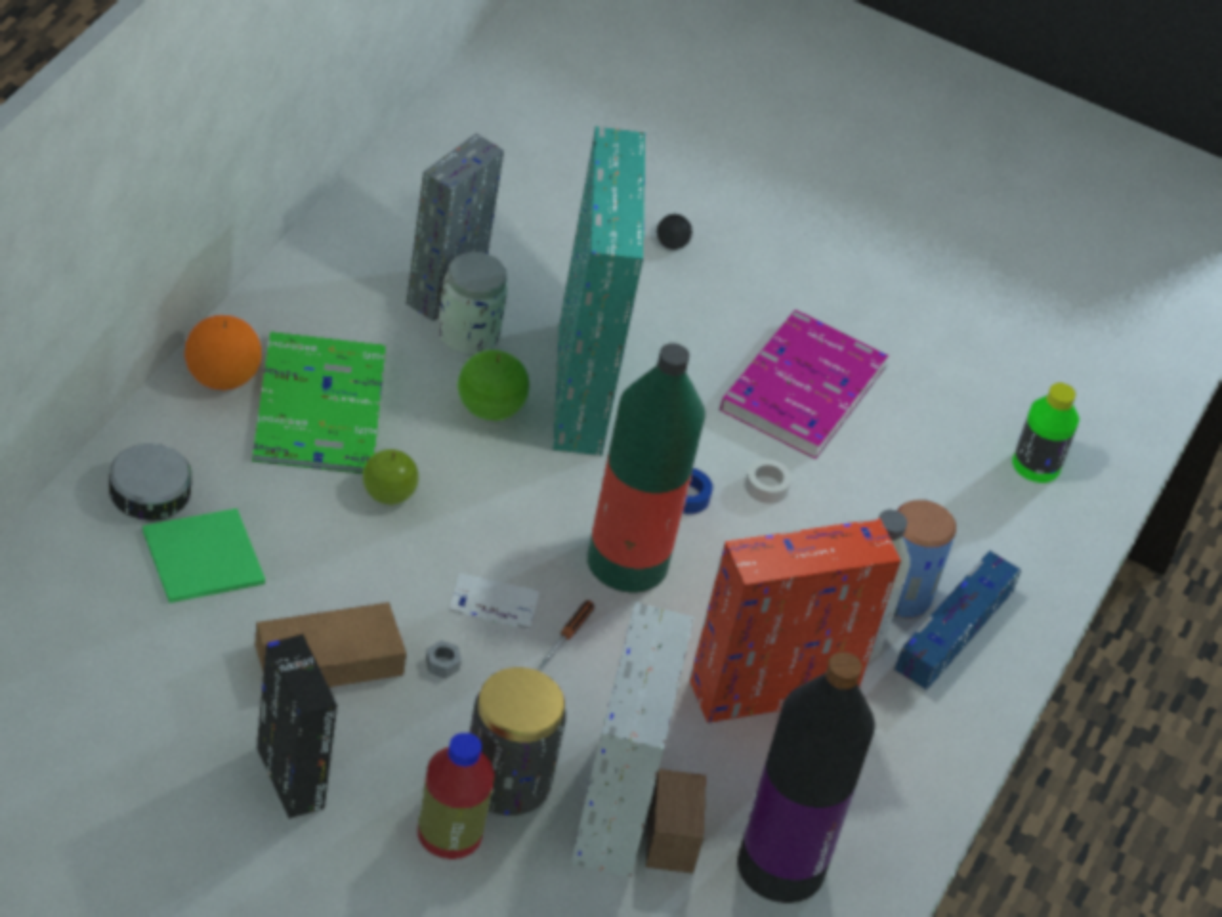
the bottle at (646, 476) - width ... 0.08 m
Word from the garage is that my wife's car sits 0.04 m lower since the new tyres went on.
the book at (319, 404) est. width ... 0.13 m
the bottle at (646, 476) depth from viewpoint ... 2.95 m
